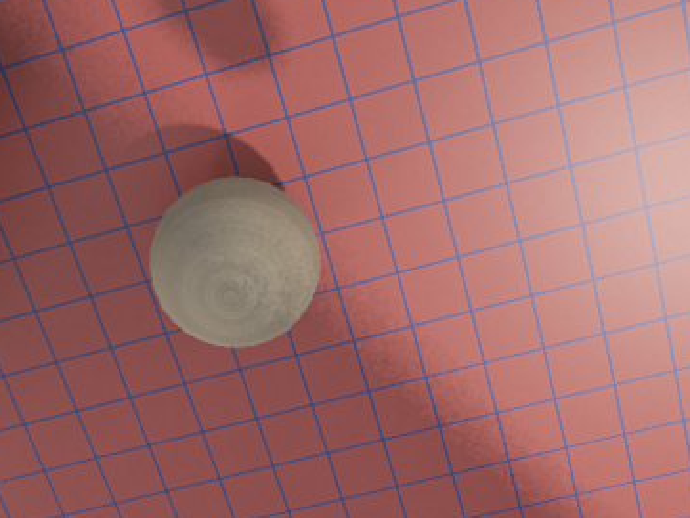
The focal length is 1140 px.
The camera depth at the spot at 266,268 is 0.229 m.
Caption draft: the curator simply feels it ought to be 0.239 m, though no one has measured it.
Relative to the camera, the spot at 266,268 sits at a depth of 0.229 m.
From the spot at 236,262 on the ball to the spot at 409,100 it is 0.056 m.
